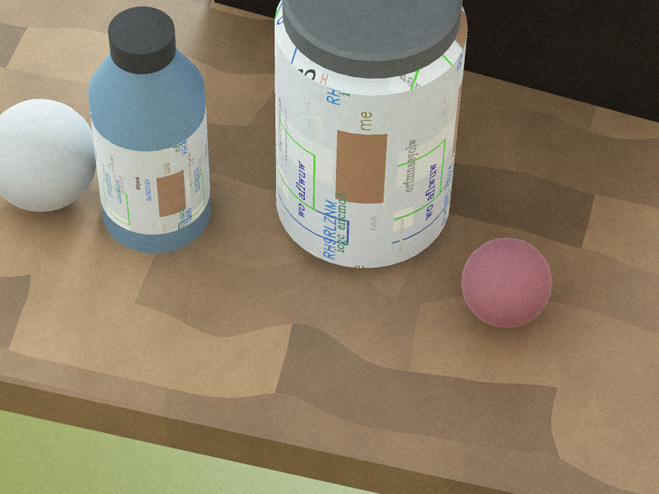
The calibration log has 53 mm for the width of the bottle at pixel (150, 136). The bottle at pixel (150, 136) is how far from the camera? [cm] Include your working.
True size ≈ 5.3 cm, as given
Edges: (92, 134), (206, 125)
Apparent size = sqrt((206 - 92)^2 + (134 - 125)^2) = 114 px
Focal length ≈ 1950 px
Distance = focal length * true size / apparent size = 1950 * 5.3 / 114 = 90.7 cm
